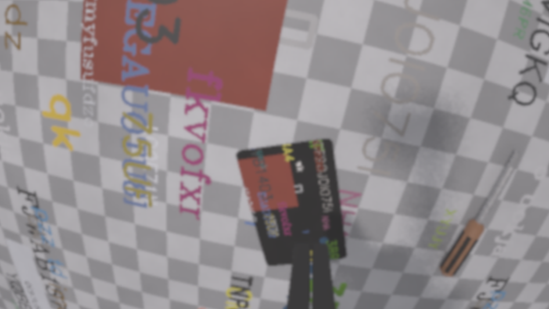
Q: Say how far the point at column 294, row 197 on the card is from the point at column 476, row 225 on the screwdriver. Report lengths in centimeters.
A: 11.5 centimeters
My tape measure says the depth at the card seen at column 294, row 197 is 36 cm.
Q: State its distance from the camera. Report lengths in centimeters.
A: 36 centimeters
